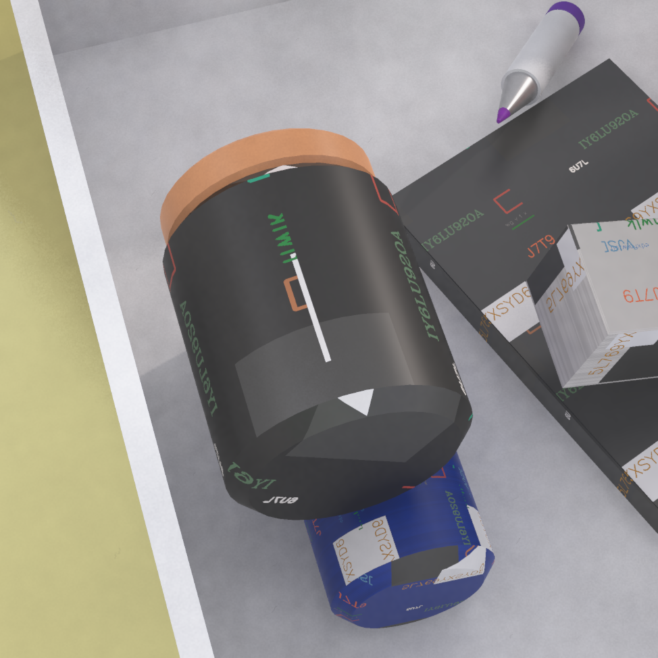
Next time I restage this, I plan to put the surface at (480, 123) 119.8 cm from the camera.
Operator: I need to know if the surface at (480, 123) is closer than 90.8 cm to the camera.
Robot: yes
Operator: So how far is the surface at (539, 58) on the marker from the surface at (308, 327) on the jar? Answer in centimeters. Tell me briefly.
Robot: Estimated: 23.8 cm.
